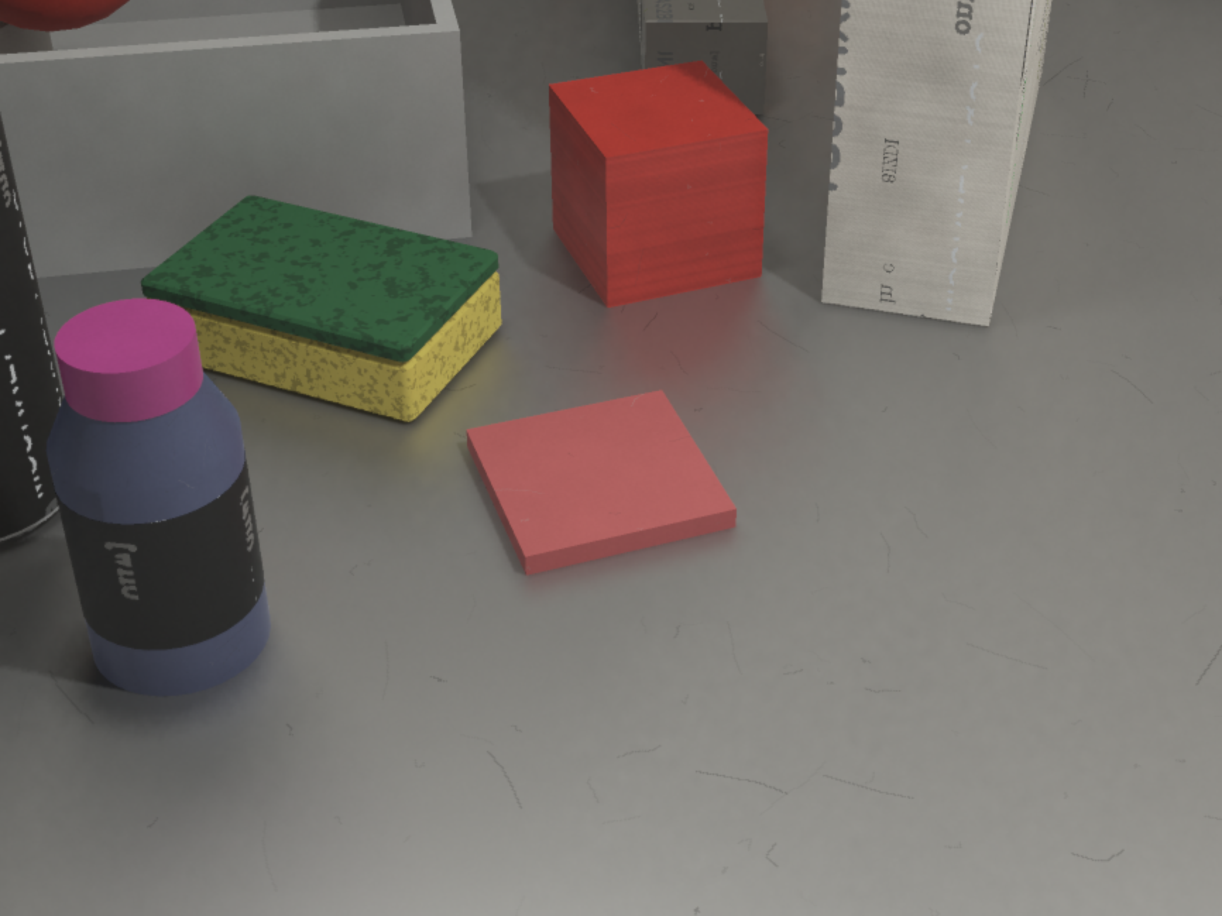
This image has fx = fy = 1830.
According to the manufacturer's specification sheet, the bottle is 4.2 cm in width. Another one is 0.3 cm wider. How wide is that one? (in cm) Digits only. 4.5
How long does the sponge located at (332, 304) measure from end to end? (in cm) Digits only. 9.9
